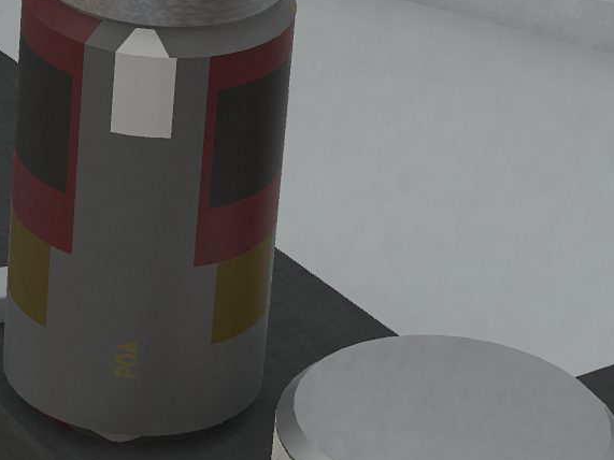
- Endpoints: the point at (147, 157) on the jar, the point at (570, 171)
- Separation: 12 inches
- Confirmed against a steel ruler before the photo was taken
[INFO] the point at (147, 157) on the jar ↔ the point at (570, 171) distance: 12 inches
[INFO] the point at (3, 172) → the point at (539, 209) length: 8.1 inches
